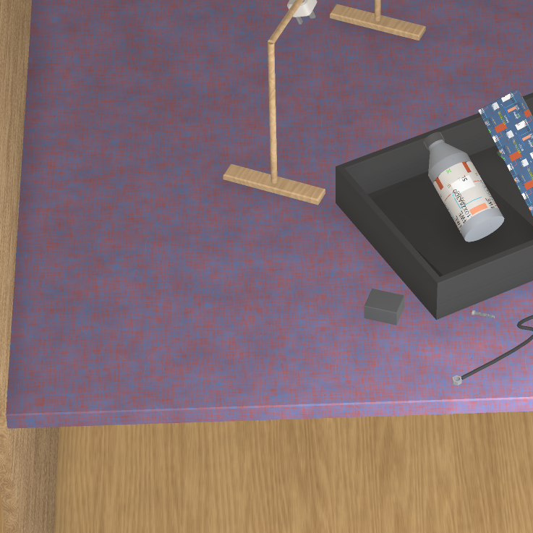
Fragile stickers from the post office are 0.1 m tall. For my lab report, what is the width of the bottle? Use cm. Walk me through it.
Depth: about 409.4 cm
Edges: (440, 195), (478, 173)
Size in the image = sqrt((478 - 440)^2 + (195 - 173)^2) = 44 px
Focal length: about 2720 px
Physical size = depth * size in the image / focal length = 409.4 * 44 / 2720 = 6.6 cm
